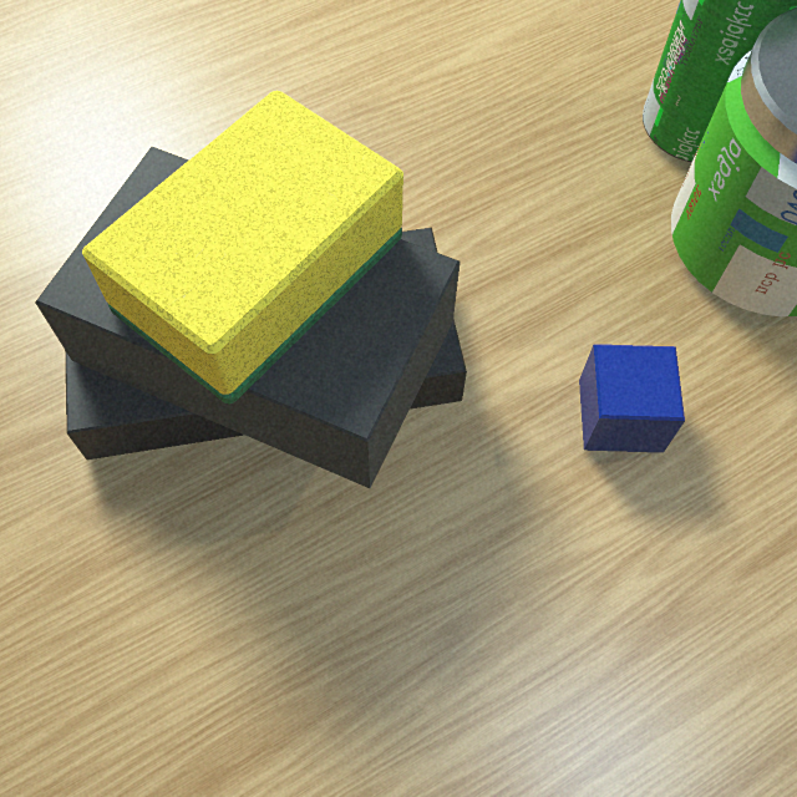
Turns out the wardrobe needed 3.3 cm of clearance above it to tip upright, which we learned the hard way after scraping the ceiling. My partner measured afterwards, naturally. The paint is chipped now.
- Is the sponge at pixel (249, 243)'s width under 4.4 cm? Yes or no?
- No.
